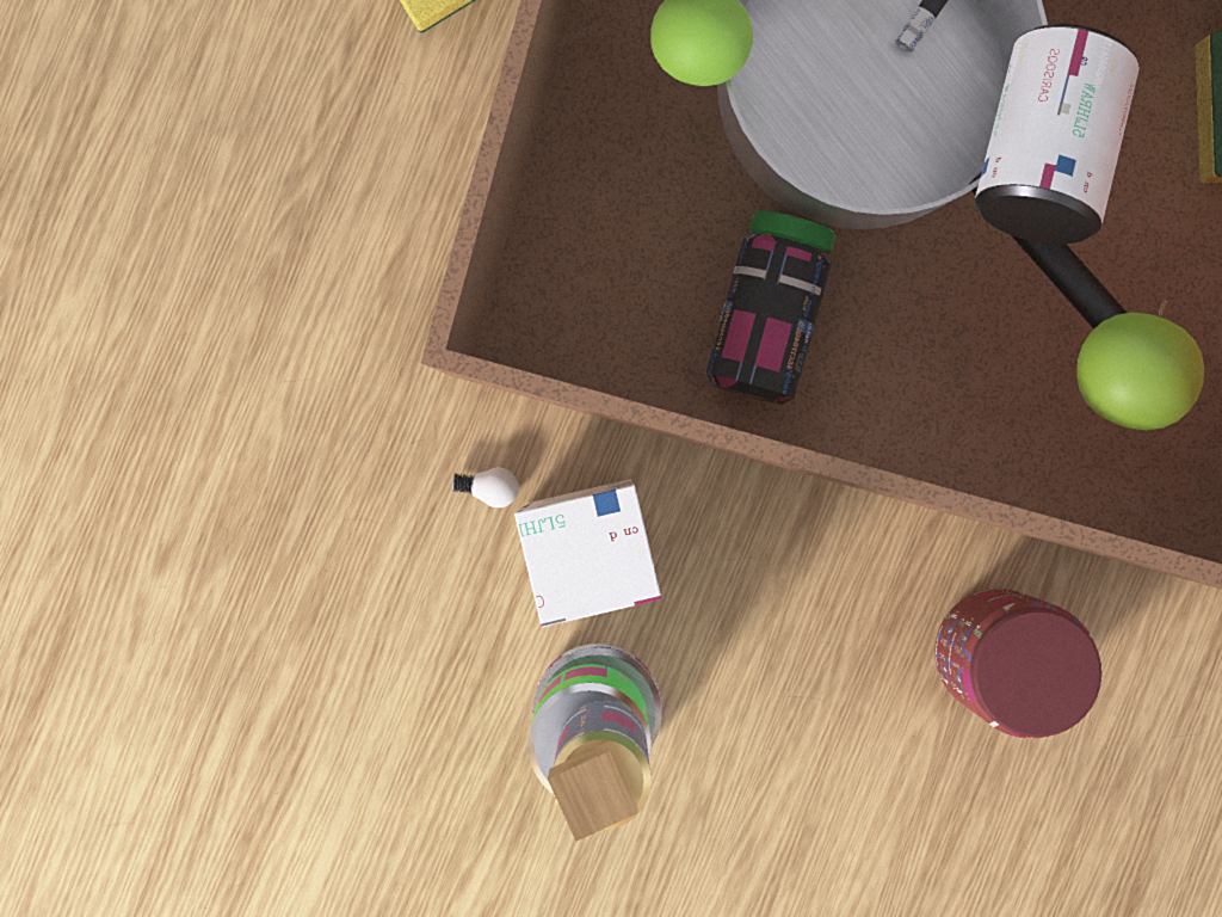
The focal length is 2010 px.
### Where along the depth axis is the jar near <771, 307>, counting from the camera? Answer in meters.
1.282 metres

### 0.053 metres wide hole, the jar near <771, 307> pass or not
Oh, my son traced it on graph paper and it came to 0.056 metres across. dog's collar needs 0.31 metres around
No

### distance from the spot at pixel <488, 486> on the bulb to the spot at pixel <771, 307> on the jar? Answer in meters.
0.211 metres

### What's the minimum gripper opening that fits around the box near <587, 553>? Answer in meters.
0.067 metres

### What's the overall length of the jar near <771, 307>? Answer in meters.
0.113 metres

